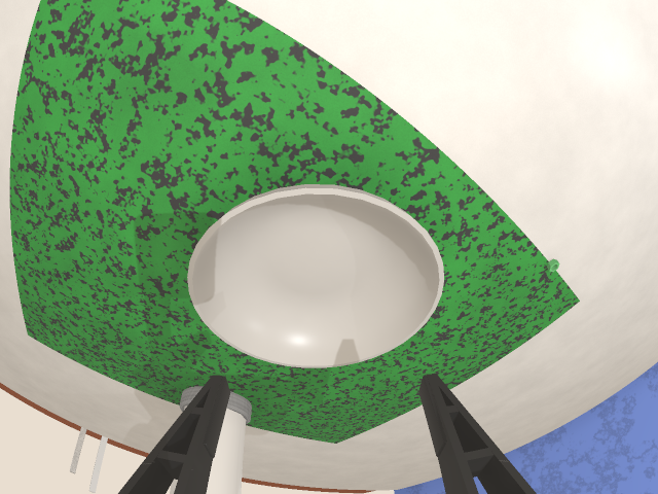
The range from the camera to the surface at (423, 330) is 0.27 m.
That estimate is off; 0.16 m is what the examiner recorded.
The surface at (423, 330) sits 0.16 m from the camera.
